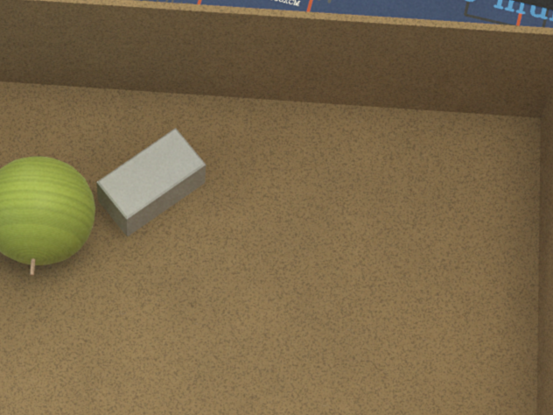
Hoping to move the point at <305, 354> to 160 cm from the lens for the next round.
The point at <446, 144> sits 146 cm from the camera.
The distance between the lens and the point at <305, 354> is 140 cm.
